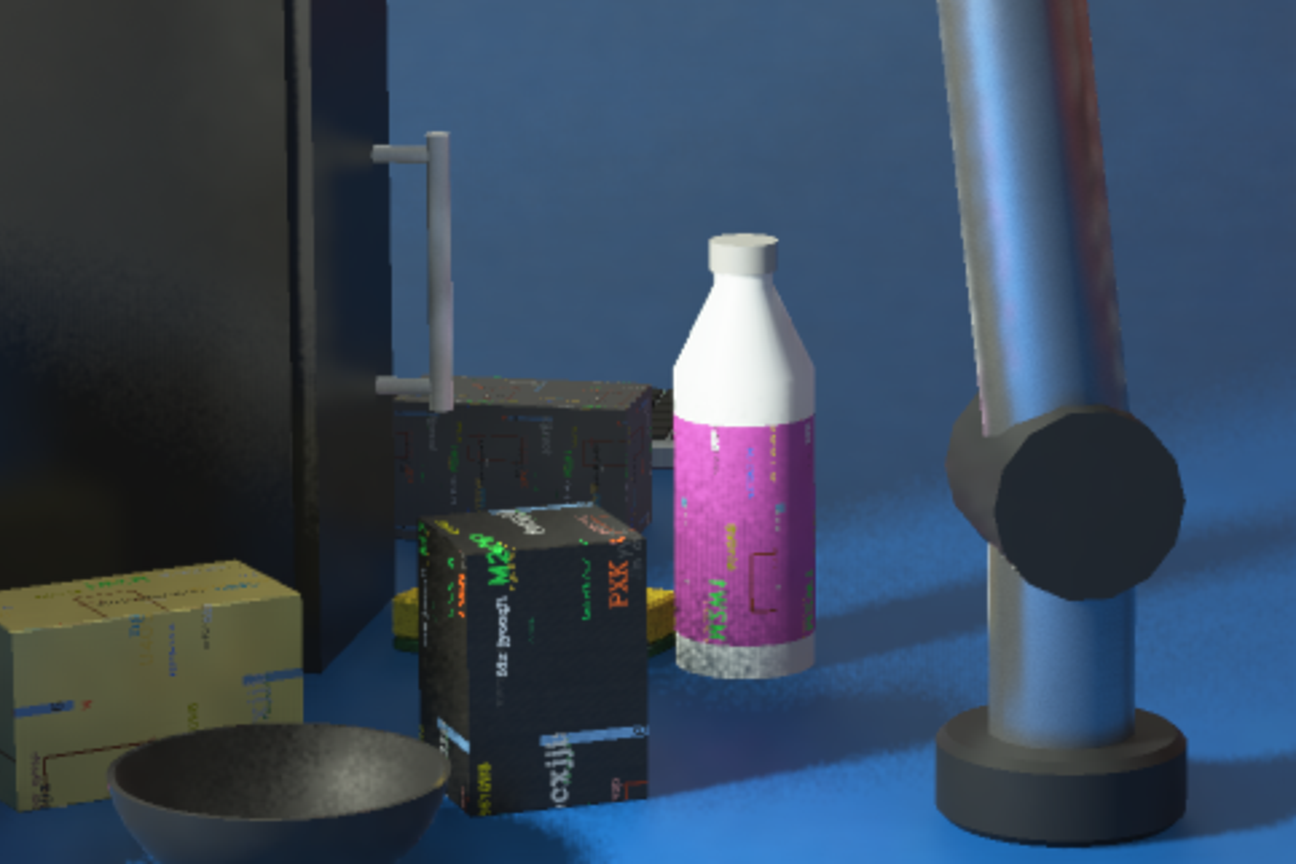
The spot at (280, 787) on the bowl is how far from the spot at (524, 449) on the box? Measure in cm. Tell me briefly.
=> Roughly 49cm in a straight line.
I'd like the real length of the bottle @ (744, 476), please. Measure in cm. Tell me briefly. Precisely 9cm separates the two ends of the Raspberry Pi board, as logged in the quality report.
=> I'd put the bottle @ (744, 476) at 20cm.
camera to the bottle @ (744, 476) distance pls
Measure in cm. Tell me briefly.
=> It's 232cm away.
